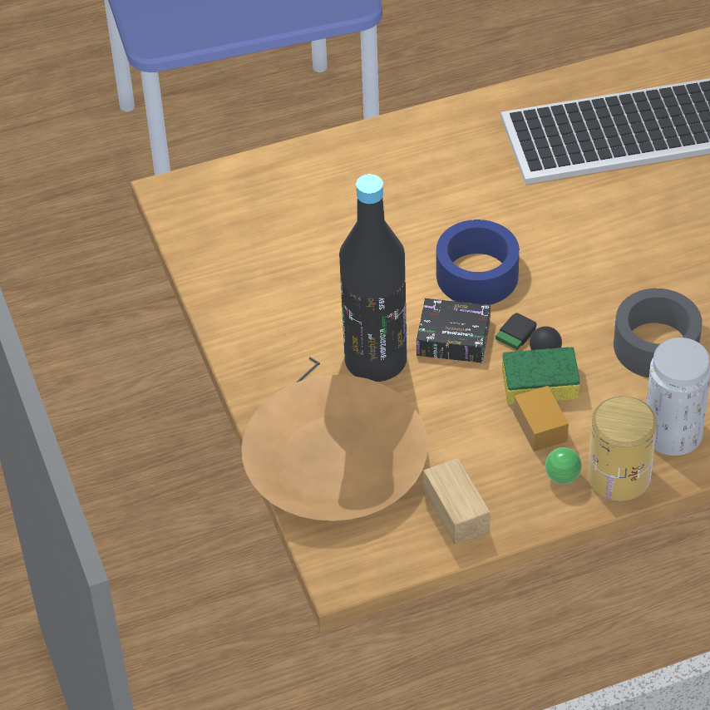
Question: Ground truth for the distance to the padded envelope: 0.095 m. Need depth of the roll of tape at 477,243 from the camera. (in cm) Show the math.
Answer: Real size: about 10.1 cm
Endpoints: (436, 262), (518, 262)
Apparent size = 518 - 436 = 82 px
Focal length: about 2310 px
Depth = focal length * real size / apparent size = 2310 * 10.1 / 82 = 284.5 cm
